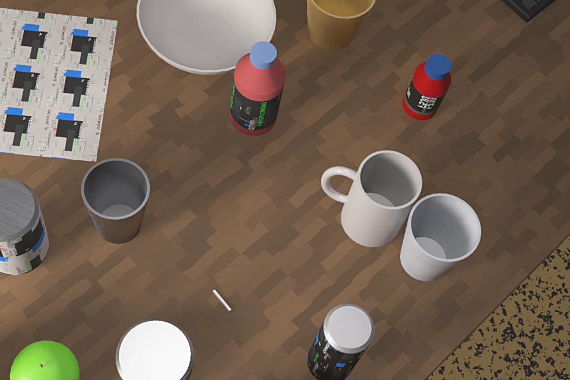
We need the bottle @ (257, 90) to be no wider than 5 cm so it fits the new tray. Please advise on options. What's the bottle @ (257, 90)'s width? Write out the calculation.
Depth ≈ 114.8 cm
Edges: (232, 85), (282, 92)
Apparent span = √((282 - 232)² + (92 - 85)²) = 50 px
Focal length ≈ 970 px
Physical span = depth · apparent span / focal length = 114.8 · 50 / 970 = 5.9 cm
